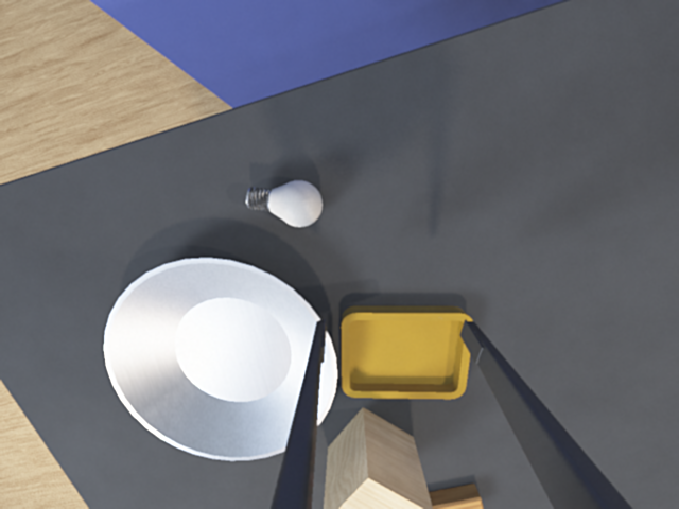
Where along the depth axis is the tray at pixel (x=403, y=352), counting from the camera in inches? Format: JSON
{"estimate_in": 7.4}
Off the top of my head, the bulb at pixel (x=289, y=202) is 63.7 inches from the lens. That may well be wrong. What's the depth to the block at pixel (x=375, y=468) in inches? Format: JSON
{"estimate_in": 6.4}
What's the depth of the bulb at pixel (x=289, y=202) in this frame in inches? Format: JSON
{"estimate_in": 5.5}
